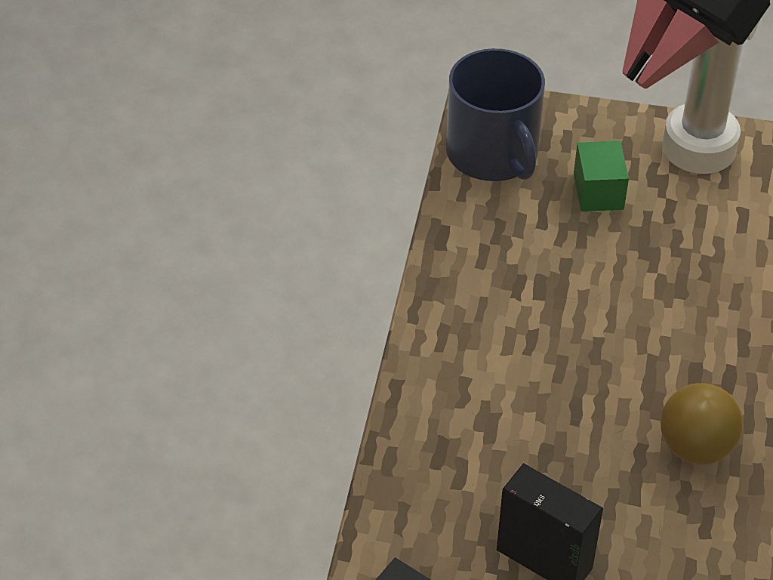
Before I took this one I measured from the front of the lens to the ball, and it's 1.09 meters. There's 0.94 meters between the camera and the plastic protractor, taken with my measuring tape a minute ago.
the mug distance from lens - 1.25 meters.
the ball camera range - 1.09 meters.
